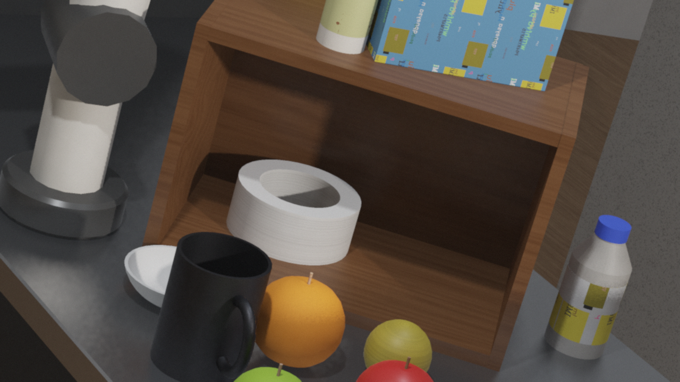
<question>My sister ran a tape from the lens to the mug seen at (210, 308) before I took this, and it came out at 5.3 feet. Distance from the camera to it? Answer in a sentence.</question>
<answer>That's 5.3 feet.</answer>
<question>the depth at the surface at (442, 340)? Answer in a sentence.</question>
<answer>The camera is 5.9 feet from the surface at (442, 340).</answer>
